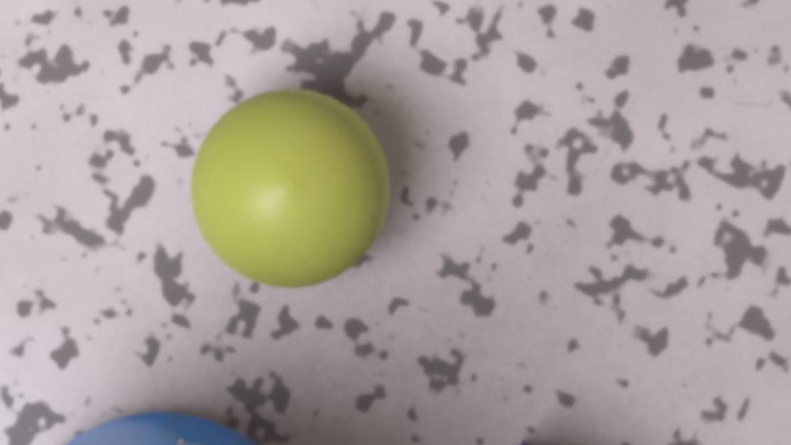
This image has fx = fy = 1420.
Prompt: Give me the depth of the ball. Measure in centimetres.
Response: 27.8 centimetres.

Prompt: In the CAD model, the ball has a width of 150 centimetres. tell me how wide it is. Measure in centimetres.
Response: About 4.1 centimetres, going by the photo. Is 150 centimetres a typo?

